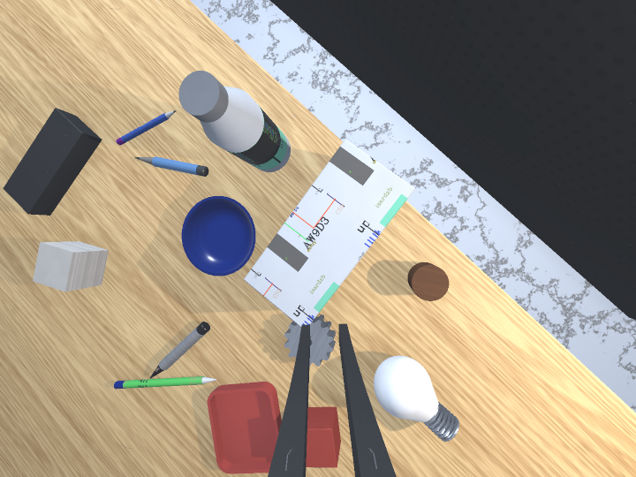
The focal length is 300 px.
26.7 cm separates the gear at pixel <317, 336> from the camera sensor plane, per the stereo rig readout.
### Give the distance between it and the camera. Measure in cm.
Depth: 26.7 cm.

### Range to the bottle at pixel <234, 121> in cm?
The depth is 19 cm.

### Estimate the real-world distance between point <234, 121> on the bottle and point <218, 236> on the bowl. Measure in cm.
I get 13.8 cm.

